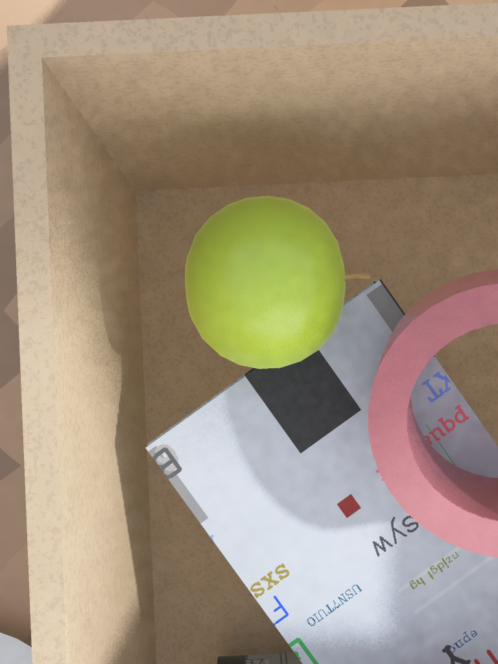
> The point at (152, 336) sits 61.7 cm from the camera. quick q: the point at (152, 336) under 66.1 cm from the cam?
Yep
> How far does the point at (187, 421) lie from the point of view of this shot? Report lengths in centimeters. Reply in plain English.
Depth: 45.8 cm.
